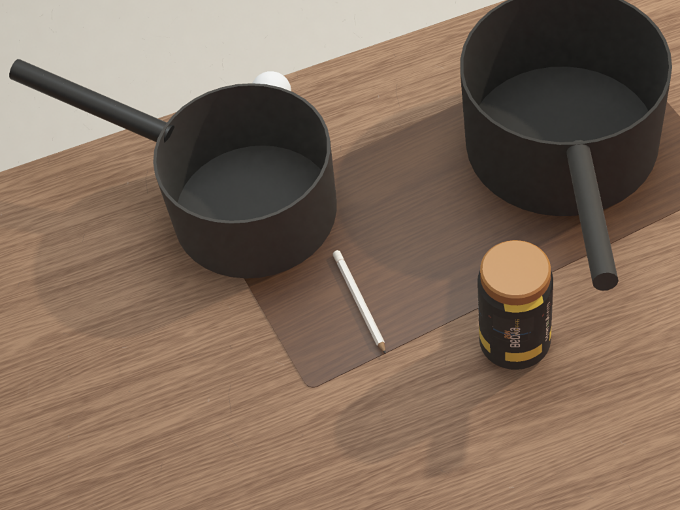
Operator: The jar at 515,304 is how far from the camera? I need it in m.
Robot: The z-distance from the camera to the jar at 515,304 is 1.32 meters.
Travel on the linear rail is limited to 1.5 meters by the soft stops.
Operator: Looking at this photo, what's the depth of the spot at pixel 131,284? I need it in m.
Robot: The z-distance from the camera to the spot at pixel 131,284 is 1.5 meters.
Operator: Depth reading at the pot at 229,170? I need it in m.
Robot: The z-distance from the camera to the pot at 229,170 is 1.56 meters.
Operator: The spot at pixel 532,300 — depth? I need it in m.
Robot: The z-distance from the camera to the spot at pixel 532,300 is 1.32 meters.
